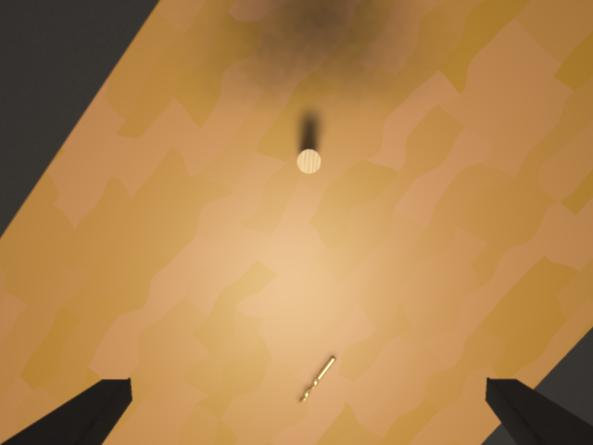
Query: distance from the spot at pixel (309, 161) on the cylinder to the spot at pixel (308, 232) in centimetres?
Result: 11 cm
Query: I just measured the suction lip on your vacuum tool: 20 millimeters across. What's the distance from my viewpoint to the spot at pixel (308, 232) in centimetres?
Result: 41.6 cm
